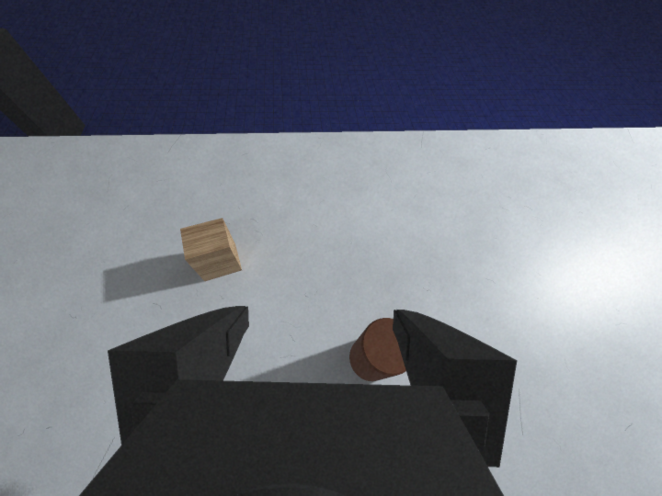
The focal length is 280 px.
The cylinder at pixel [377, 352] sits 218 millimetres from the camera.
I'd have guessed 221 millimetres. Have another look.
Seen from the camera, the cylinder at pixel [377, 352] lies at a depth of 218 millimetres.
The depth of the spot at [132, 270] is 321 millimetres.
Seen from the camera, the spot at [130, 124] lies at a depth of 1627 millimetres.
